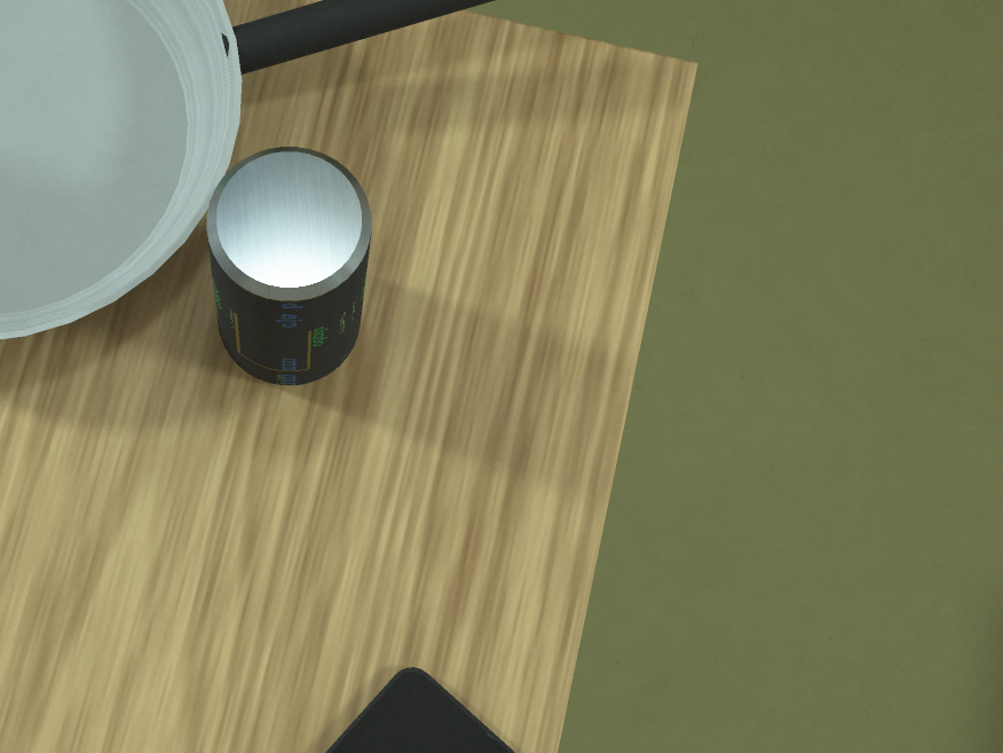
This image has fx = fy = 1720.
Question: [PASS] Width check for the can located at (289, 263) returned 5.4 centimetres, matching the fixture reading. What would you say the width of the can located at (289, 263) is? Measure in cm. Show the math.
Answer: Real span = 5.4 cm (from the question)
No estimate is needed, so the answer is 5.4 cm.
